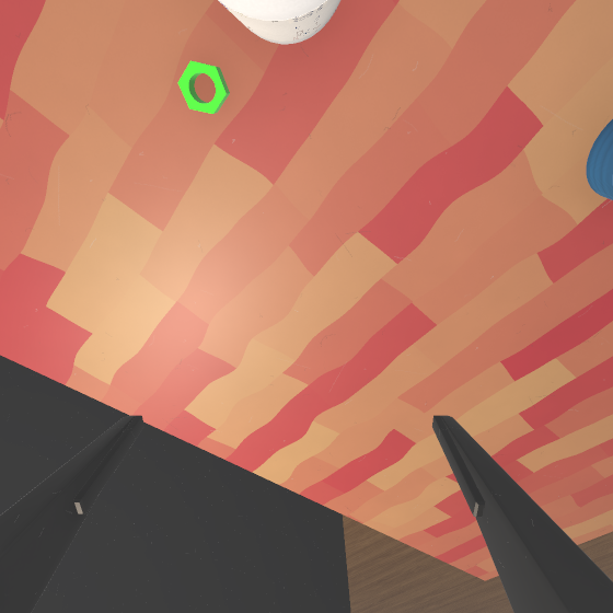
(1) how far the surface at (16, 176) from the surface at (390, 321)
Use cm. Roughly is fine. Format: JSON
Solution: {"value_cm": 24}
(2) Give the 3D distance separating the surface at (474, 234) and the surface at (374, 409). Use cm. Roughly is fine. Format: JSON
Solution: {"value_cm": 16}
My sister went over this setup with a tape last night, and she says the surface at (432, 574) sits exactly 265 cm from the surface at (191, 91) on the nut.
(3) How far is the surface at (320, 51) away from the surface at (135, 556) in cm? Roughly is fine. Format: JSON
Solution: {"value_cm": 54}
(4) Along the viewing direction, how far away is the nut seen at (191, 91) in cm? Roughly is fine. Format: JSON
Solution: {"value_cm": 15}
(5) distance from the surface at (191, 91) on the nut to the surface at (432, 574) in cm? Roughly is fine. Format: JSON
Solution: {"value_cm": 265}
